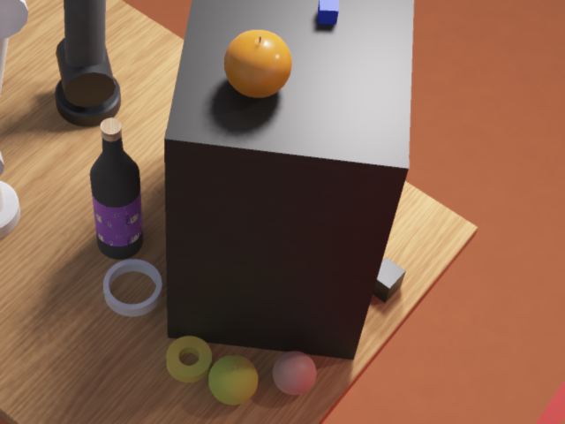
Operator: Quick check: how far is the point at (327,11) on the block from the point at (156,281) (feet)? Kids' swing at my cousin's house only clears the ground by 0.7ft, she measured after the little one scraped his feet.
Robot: ~1.8ft
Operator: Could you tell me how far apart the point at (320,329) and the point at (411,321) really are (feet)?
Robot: ~3.9ft
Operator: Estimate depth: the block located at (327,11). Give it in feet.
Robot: ~4.7ft
